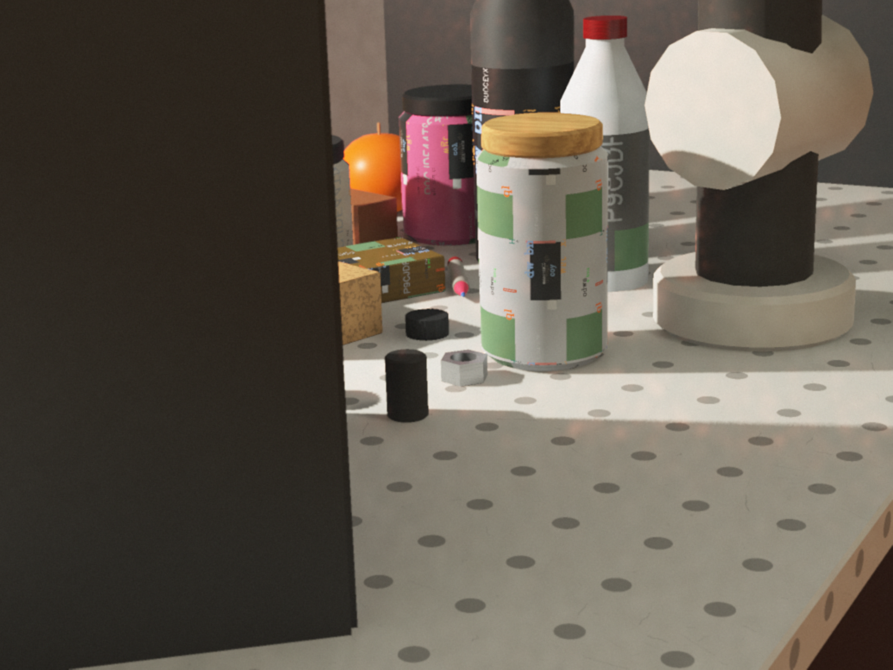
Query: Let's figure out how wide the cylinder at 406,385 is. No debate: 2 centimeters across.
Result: 2 centimeters
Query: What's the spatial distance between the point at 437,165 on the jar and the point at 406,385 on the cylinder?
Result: 34 centimeters
